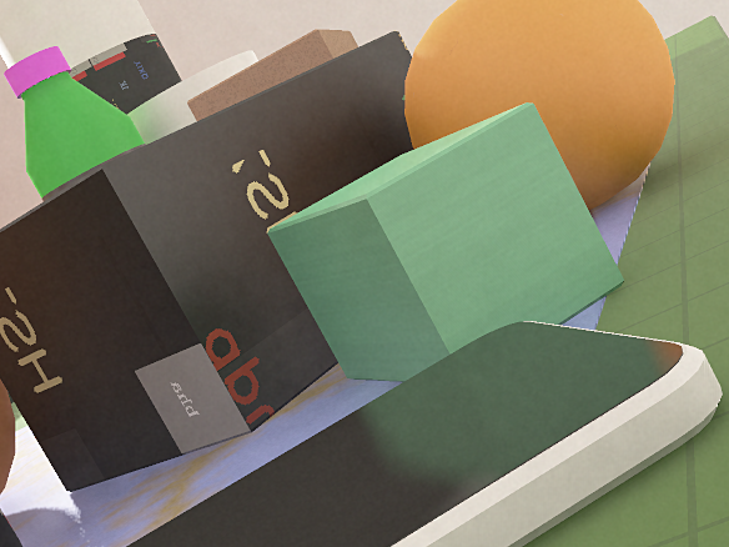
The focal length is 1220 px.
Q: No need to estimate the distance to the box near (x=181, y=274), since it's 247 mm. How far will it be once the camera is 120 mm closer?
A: 127 mm
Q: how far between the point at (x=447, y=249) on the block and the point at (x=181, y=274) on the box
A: 73 mm
